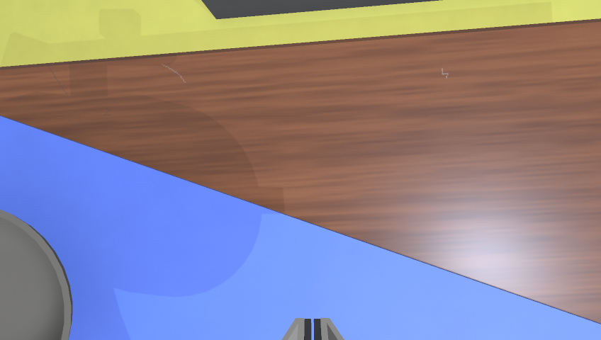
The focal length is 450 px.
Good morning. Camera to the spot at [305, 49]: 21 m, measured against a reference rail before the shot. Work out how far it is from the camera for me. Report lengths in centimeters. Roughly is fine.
That 21 m doesn't fit this picture. I'd estimate 21 cm.
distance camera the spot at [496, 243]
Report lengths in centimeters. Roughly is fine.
Roughly 21 cm.
